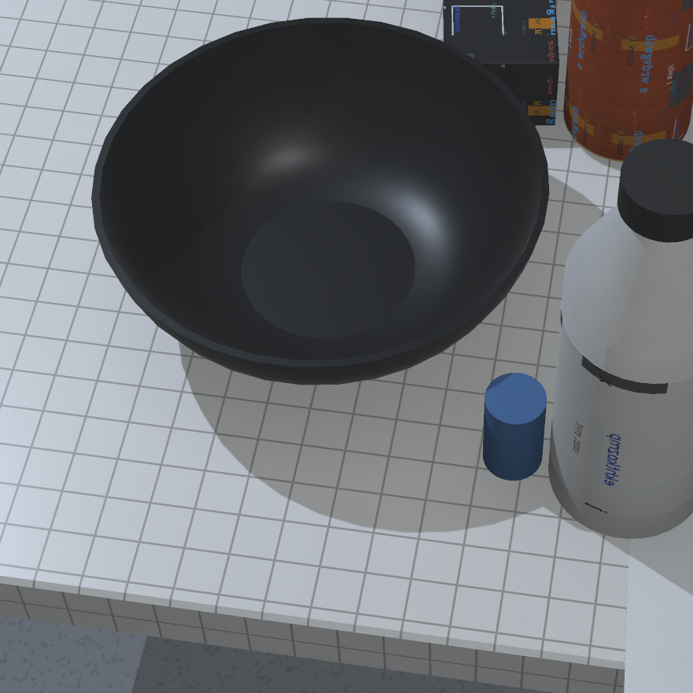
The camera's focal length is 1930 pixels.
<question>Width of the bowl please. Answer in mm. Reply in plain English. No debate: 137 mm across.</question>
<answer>The span of the bowl from edge to edge is 137 mm.</answer>
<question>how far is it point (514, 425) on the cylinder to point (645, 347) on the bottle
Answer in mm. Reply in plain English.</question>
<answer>In the real scene, point (514, 425) on the cylinder and point (645, 347) on the bottle are separated by 75 mm, point to point.</answer>
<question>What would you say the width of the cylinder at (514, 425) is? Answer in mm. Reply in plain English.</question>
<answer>The width of the cylinder at (514, 425) is 17 mm.</answer>
